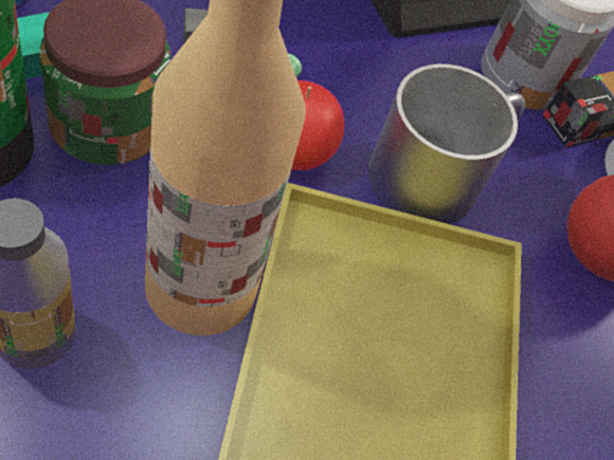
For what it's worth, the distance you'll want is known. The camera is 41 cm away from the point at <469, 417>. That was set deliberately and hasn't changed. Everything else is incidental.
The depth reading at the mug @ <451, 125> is 49.5 cm.
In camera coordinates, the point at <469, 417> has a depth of 41 cm.
